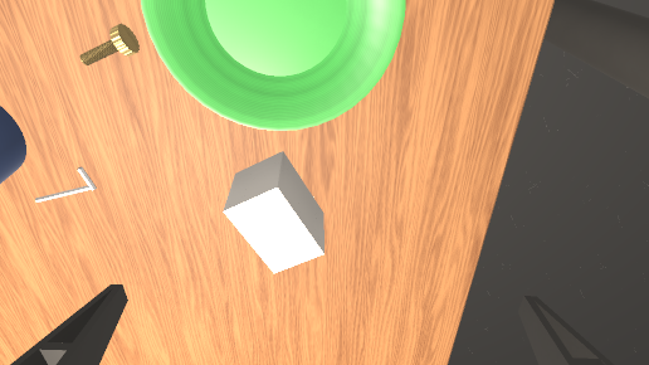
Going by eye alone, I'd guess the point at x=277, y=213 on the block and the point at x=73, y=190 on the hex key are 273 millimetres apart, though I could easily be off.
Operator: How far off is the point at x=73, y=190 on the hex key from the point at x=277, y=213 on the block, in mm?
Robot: Around 178 millimetres, point to point.
